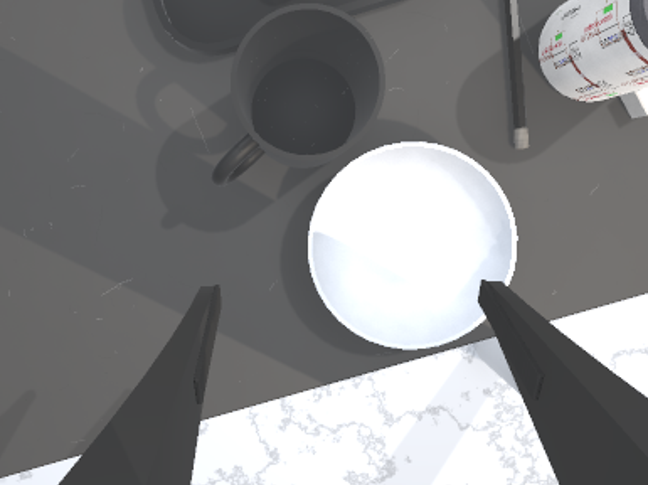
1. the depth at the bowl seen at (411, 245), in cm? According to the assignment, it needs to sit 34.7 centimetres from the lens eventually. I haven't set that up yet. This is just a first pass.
approx. 39.2 centimetres
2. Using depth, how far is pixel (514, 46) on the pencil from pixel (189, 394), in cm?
approx. 36.4 centimetres
